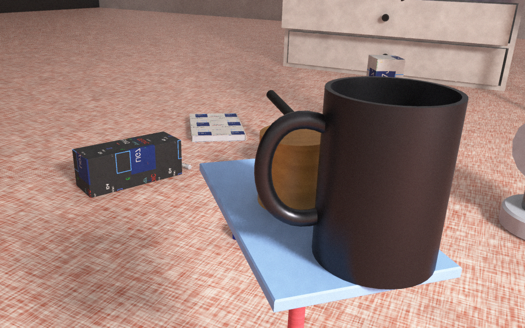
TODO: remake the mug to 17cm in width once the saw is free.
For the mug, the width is 10cm.
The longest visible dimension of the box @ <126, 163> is 20cm.
